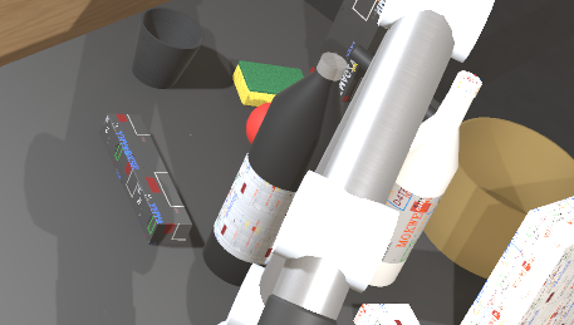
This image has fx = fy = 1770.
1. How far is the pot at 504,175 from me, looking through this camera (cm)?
approximately 242 cm
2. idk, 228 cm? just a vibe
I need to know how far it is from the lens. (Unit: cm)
approximately 242 cm
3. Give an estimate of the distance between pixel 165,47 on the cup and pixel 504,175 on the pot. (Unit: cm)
approximately 50 cm
